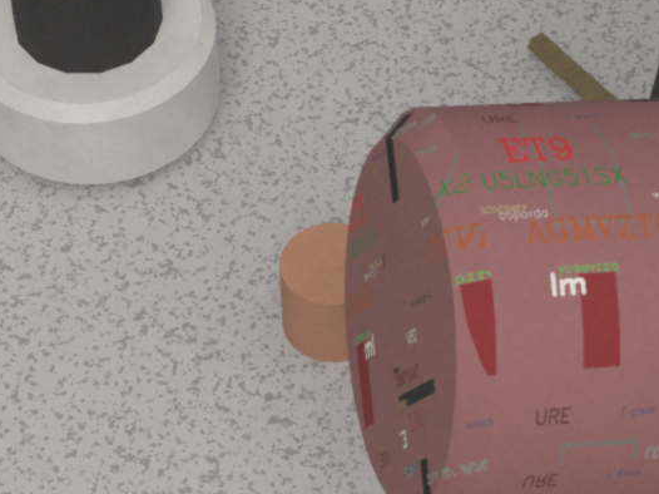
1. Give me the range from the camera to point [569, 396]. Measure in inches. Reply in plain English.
21 inches.
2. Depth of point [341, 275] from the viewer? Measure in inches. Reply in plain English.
30.4 inches.
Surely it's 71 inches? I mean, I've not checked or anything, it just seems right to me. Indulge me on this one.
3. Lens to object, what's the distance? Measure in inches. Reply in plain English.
I'd estimate 30.4 inches.
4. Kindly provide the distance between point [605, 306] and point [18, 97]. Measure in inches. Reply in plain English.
It's about 12.4 inches.
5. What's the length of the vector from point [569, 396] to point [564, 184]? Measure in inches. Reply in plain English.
It's about 1.6 inches.
